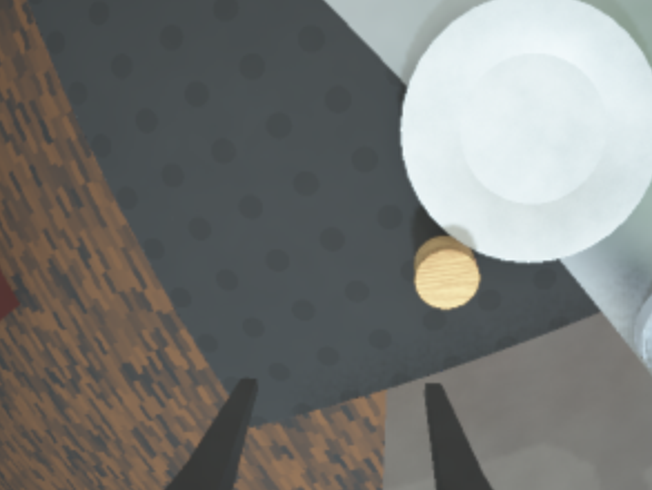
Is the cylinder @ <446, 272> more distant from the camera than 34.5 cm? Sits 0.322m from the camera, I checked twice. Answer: No
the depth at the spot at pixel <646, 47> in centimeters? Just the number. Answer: 27.7
